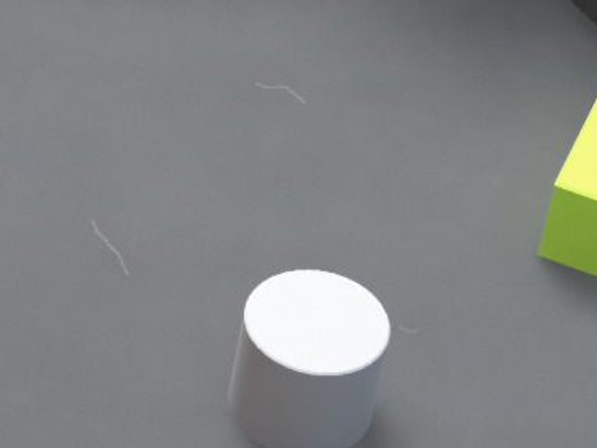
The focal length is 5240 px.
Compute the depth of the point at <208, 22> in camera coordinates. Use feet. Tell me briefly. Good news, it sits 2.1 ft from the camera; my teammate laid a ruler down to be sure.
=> 2.1 ft, as you mentioned.
